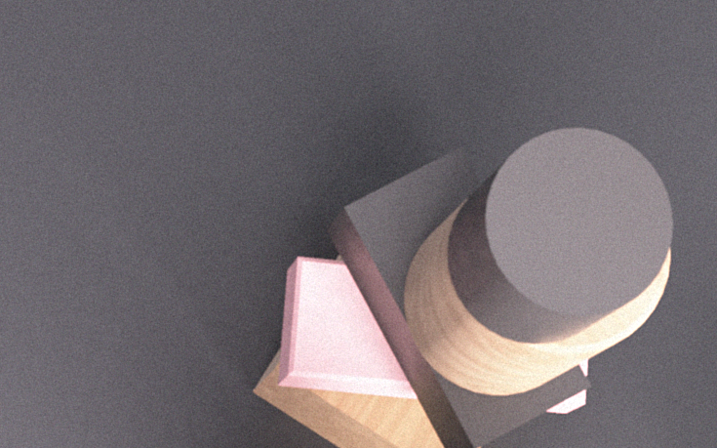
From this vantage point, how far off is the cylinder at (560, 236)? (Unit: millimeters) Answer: 537 mm
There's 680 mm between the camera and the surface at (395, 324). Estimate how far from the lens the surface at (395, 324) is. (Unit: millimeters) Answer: 680 mm
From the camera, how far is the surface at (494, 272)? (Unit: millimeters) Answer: 553 mm
